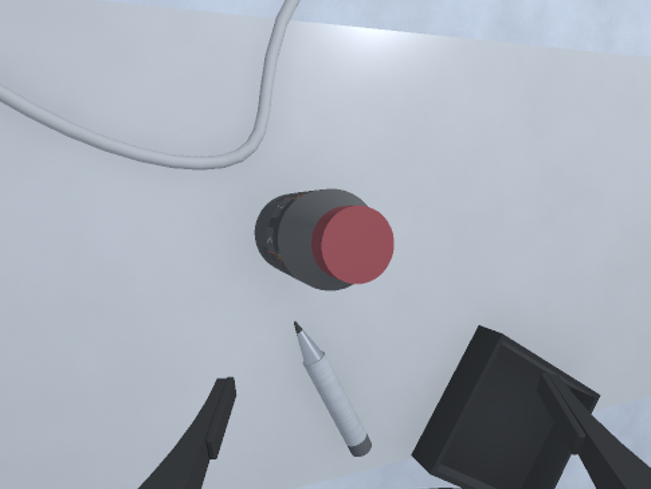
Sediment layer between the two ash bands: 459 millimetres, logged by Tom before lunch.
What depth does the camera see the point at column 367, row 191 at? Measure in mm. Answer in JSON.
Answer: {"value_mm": 281}
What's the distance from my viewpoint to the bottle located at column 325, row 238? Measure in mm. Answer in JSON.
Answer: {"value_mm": 173}
